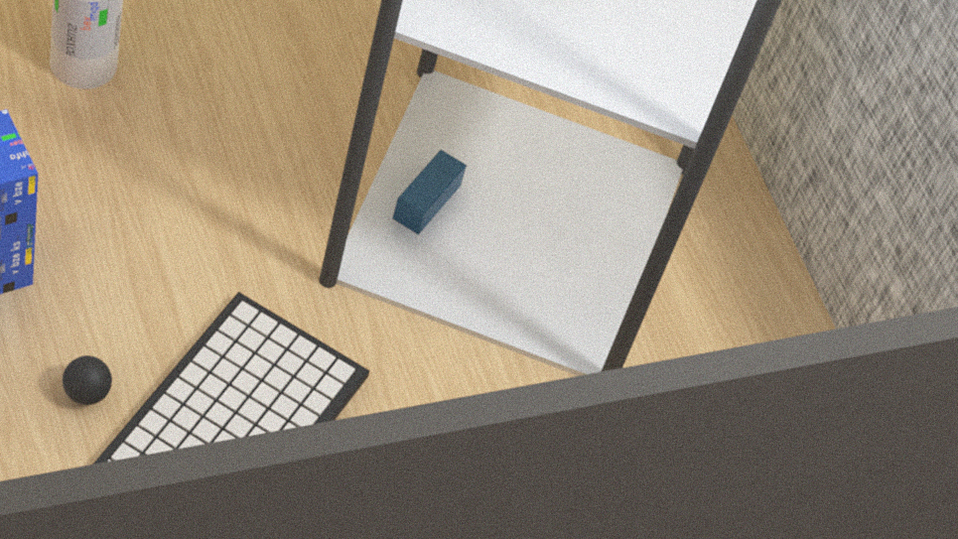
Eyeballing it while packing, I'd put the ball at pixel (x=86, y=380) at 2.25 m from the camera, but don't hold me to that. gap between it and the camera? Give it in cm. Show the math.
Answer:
Physical span ≈ 3.8 cm
Edge pixels: (63, 380), (111, 380)
Span in the image = 111 − 63 = 48 px
Focal length ≈ 2300 px
Distance from the camera = focal length × physical span ÷ span in the image = 2300 × 3.8 ÷ 48 = 182.1 cm
